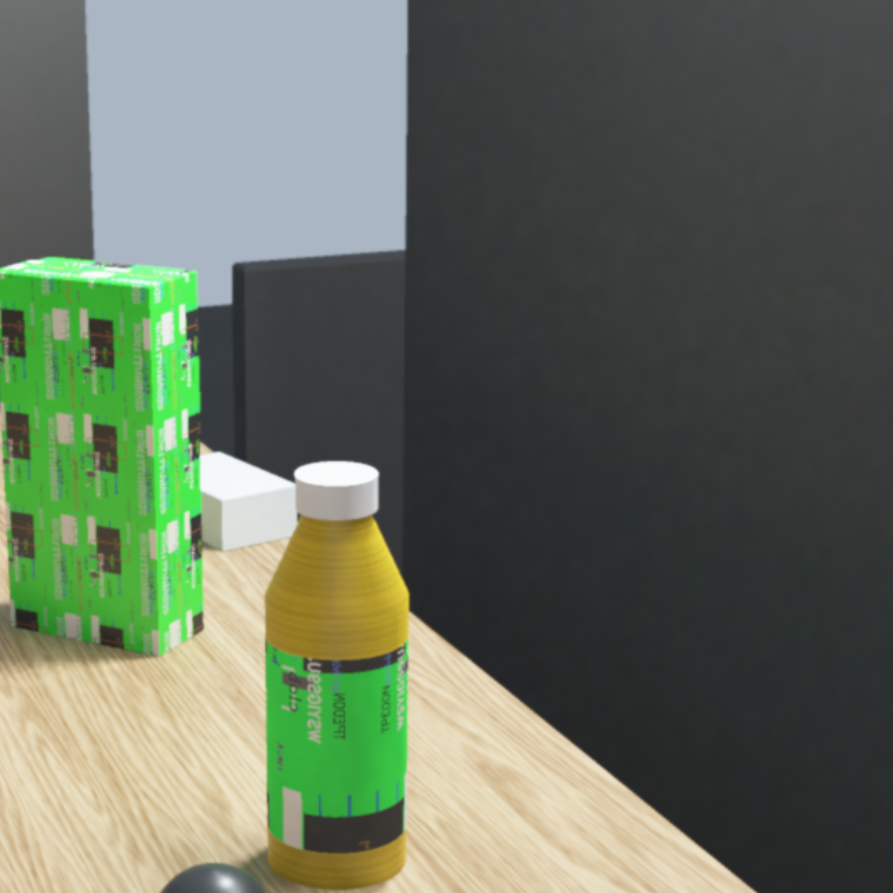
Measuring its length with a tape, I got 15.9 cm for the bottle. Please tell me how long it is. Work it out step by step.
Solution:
Physical size = 15.9 cm (your figure)
Answer: 15.9 cm
